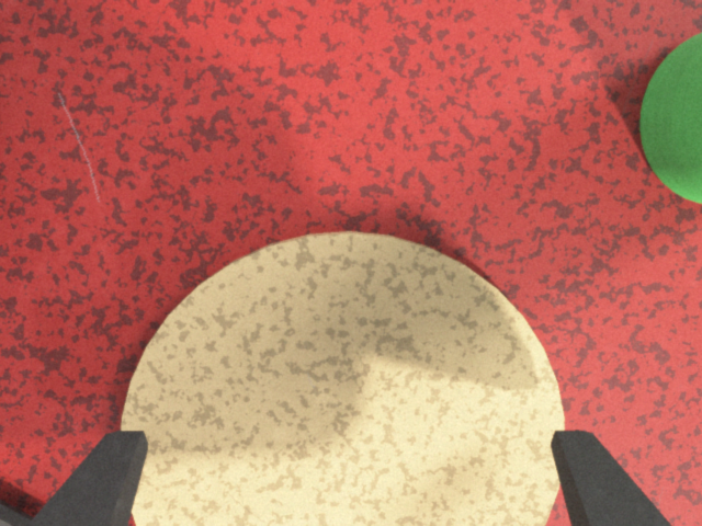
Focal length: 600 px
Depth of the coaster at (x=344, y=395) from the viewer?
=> In camera coordinates, the coaster at (x=344, y=395) has a depth of 0.122 m.
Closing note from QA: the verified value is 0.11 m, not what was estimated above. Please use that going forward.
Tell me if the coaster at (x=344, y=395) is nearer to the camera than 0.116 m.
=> Yes
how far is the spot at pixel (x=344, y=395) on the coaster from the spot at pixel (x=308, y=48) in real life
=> A string stretched from the spot at pixel (x=344, y=395) on the coaster to the spot at pixel (x=308, y=48) would measure 0.061 m.
